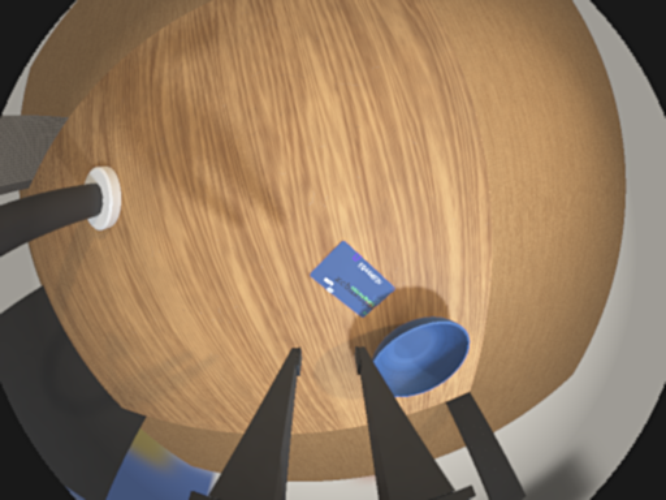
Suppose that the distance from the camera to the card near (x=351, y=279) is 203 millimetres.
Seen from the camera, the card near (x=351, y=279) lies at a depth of 203 millimetres.
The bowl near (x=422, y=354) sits 236 millimetres from the camera.
